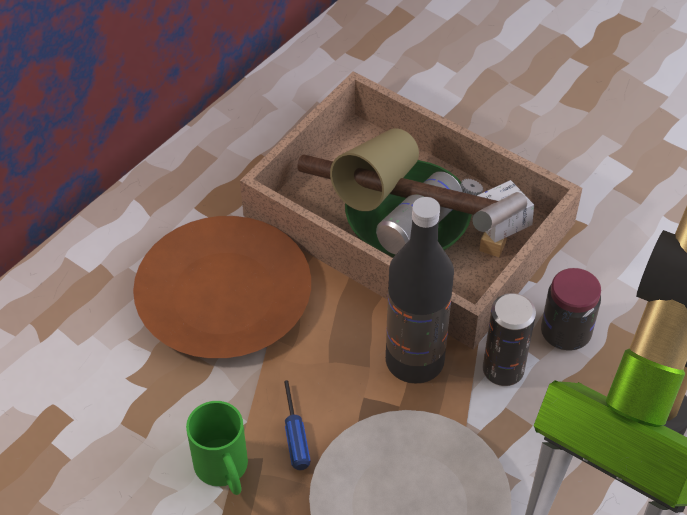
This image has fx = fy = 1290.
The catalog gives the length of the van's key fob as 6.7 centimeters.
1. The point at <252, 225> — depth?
~177 centimeters
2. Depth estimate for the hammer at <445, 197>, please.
~168 centimeters
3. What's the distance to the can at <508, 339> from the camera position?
~155 centimeters
